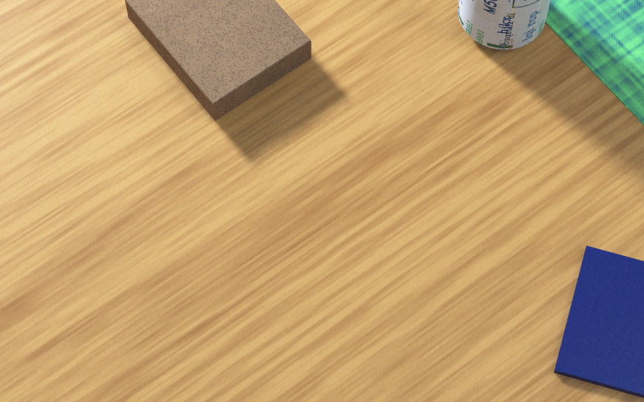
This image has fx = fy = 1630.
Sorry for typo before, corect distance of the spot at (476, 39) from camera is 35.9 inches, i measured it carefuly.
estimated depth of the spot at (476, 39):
35.9 inches
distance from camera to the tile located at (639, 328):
33 inches
